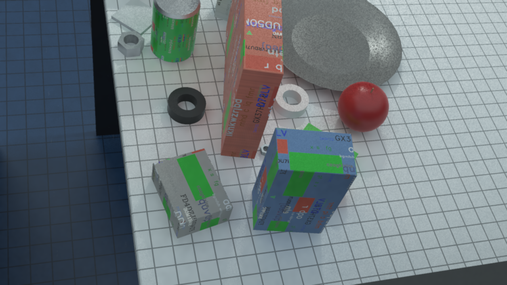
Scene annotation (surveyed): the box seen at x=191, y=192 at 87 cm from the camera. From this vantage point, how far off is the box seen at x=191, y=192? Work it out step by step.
Depth = 87.0 cm (given)
So the depth is 87.0 cm.
